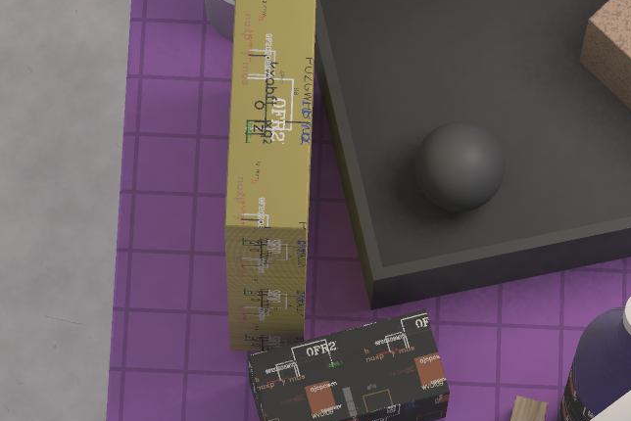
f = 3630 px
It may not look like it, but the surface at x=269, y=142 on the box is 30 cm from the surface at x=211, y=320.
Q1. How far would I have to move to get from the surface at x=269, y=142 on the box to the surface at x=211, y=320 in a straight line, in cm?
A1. 30 cm

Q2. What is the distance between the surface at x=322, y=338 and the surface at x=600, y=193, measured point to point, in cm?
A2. ~25 cm

